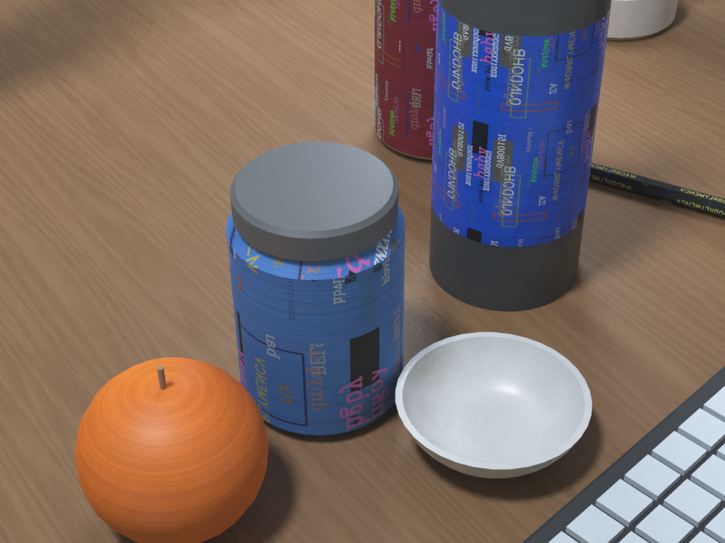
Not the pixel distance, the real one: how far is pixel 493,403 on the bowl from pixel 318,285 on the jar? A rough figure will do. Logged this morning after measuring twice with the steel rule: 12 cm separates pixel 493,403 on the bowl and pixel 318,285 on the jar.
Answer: 12 cm
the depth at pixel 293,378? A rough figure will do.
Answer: 54 cm
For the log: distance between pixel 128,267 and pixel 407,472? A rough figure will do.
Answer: 21 cm
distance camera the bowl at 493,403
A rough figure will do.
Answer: 57 cm
